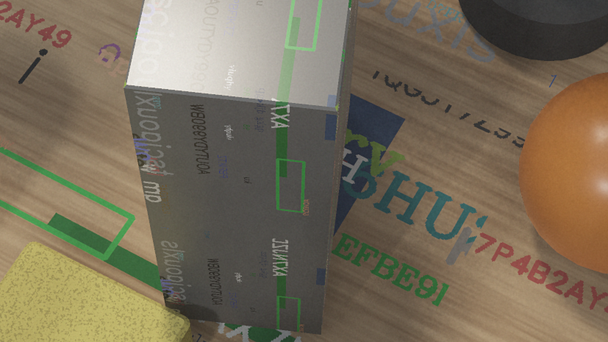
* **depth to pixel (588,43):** 22.5 inches.
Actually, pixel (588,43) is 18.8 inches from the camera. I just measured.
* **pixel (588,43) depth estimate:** 18.8 inches.
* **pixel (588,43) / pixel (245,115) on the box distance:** 7.9 inches.
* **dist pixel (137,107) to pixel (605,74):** 6.7 inches.
